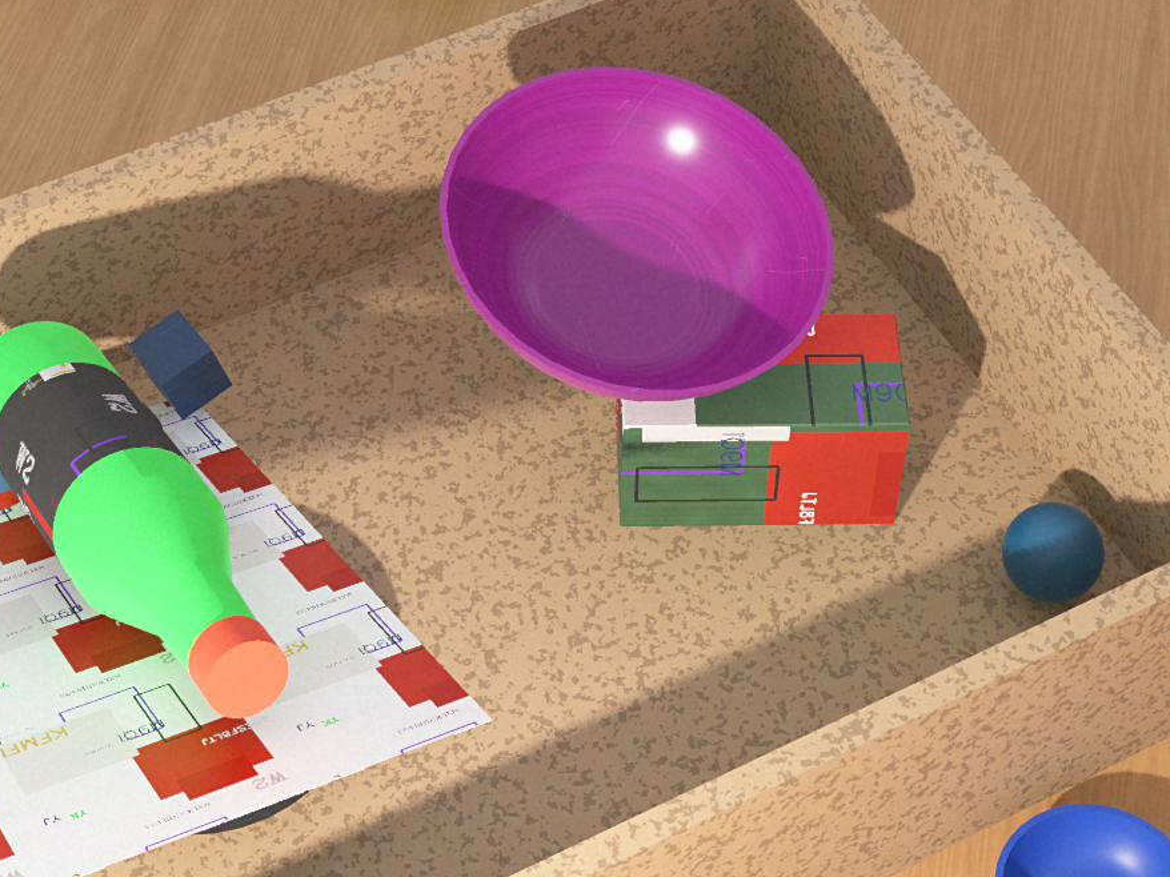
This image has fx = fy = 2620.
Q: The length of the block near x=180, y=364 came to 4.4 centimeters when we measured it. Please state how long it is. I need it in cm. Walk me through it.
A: Physical size ≈ 4.4 cm (as stated)
Answer: 4.4 cm
